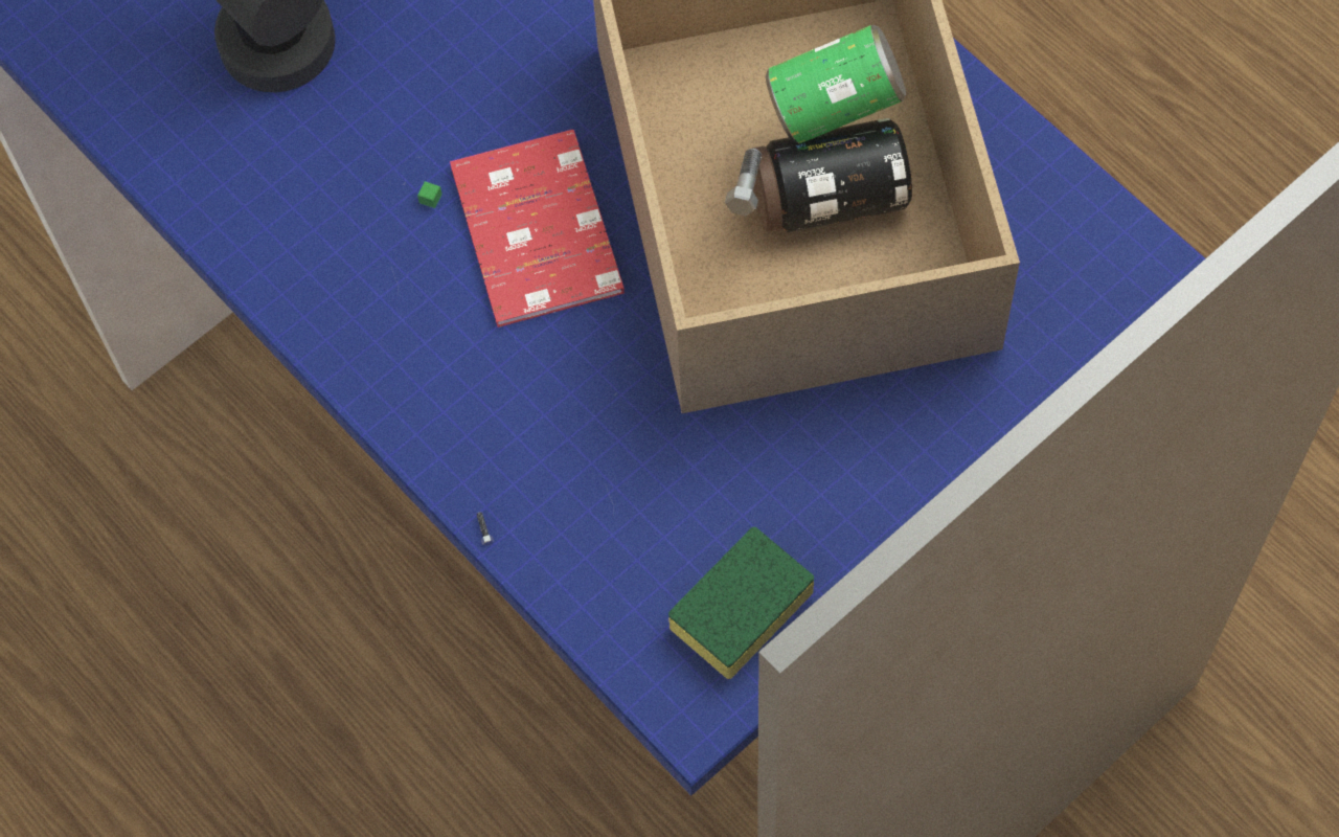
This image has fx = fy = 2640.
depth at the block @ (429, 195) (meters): 2.48
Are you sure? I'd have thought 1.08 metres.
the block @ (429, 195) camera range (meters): 2.48
